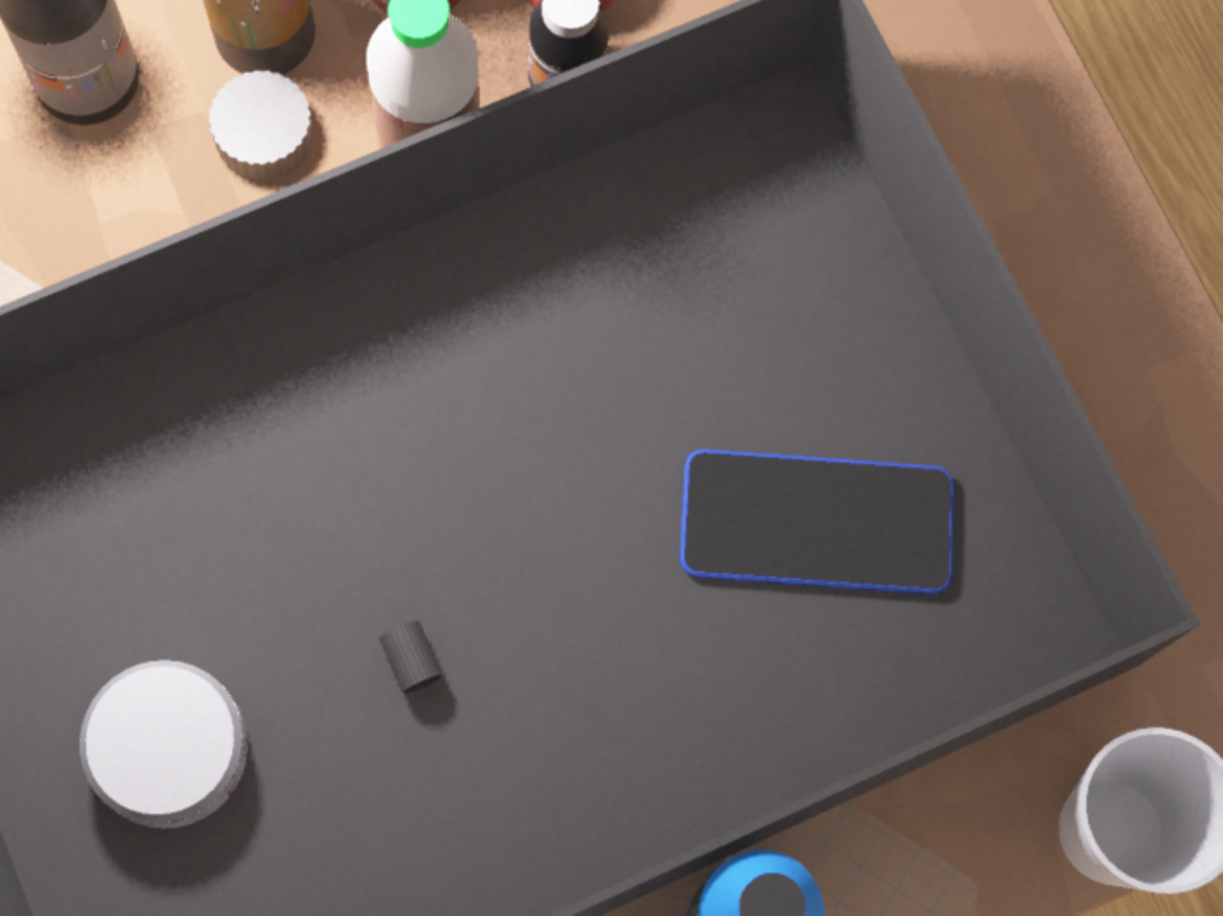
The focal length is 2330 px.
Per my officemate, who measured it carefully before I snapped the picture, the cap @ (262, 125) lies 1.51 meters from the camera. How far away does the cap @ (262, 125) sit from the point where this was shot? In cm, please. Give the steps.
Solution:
Distance from the camera = 151.0 cm (given)
So the depth is 151.0 cm.
